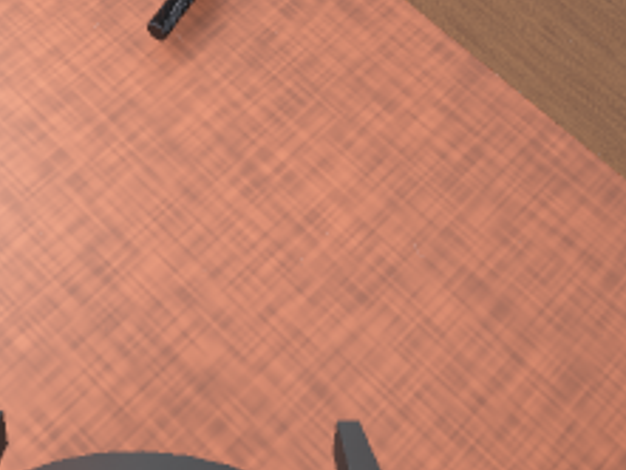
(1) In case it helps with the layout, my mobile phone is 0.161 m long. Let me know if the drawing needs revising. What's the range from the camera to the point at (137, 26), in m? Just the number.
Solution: 0.38
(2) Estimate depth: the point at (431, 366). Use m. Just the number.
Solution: 0.339
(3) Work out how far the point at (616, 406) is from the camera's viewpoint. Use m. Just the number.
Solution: 0.349
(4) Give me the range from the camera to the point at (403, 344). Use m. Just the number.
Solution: 0.34
